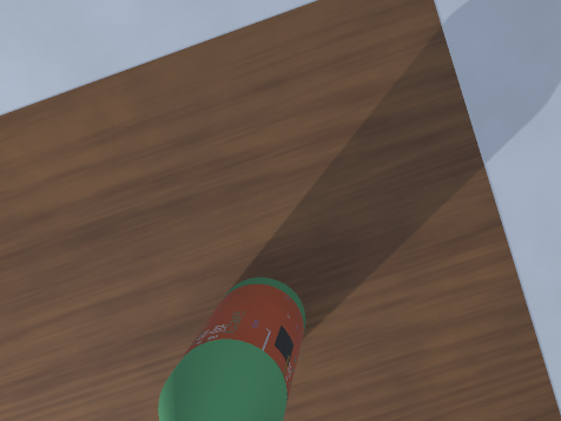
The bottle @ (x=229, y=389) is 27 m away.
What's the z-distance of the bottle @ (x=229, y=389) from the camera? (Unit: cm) That 27 m doesn't fit this picture. I'd estimate 26.6 centimeters.
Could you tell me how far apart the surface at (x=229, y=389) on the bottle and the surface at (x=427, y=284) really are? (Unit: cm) 17 centimeters
